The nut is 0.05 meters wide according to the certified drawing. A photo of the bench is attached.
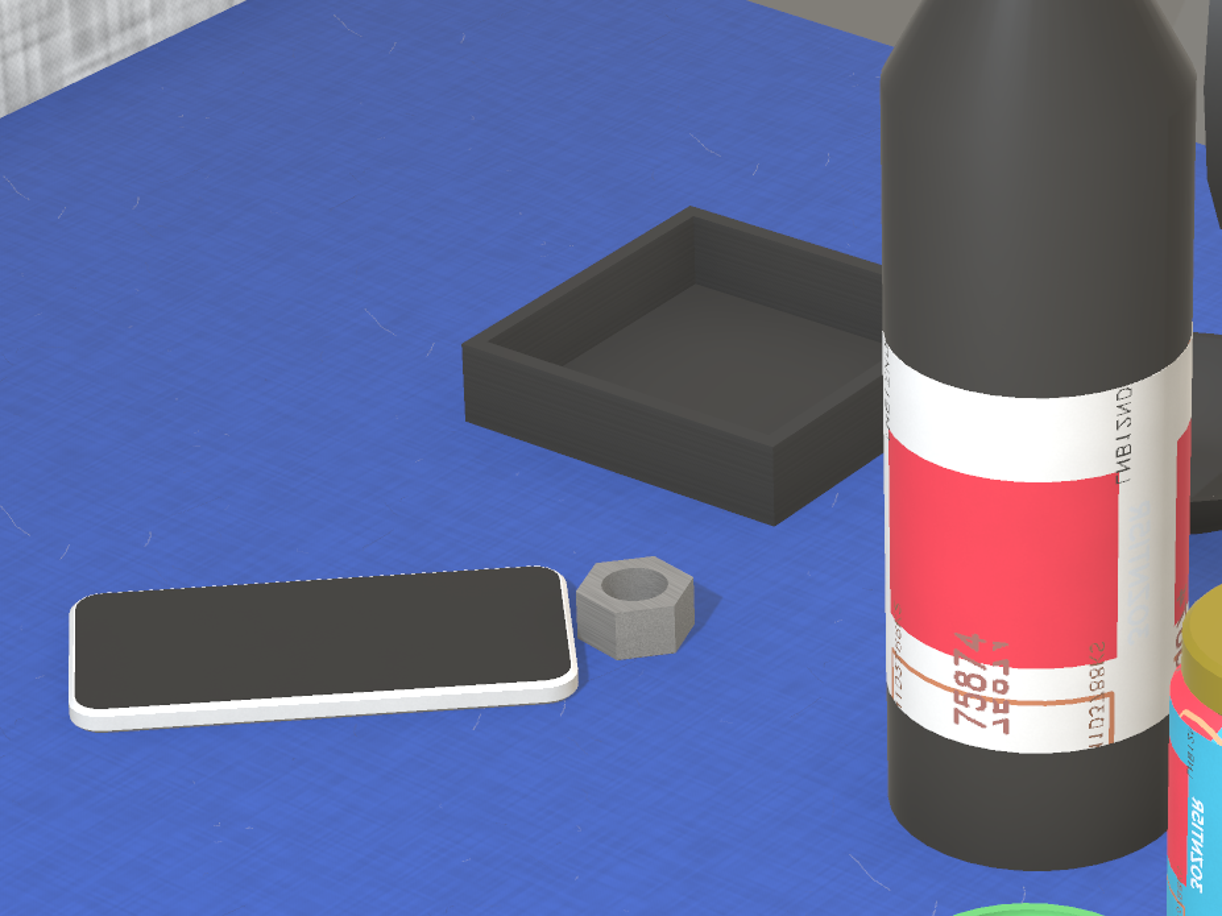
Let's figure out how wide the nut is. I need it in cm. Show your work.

Actual span ≈ 5.0 cm (your figure)
So the width is 5.0 cm.
